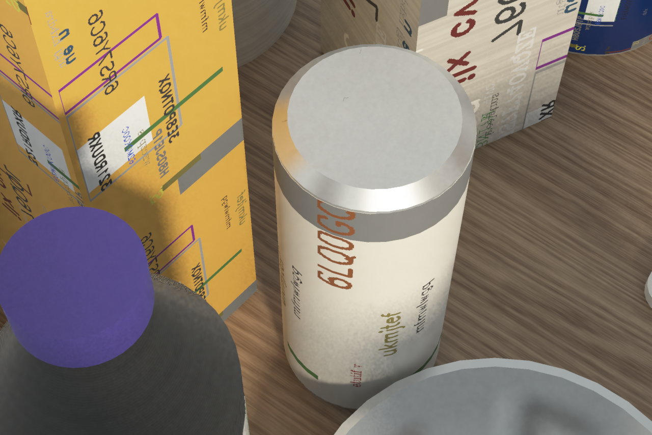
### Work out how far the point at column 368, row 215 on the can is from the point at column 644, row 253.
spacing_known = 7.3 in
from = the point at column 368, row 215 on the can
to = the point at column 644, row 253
I get 7.3 in.

